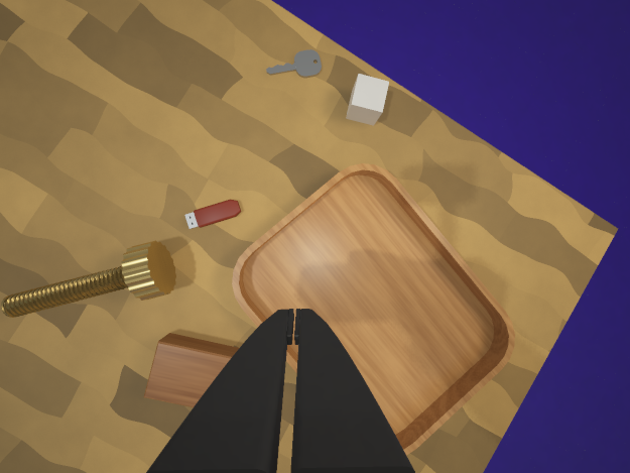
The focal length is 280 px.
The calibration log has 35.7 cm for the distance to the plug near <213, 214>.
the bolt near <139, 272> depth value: 29.9 cm.
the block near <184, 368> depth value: 32.8 cm.
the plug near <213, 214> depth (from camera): 35.7 cm.
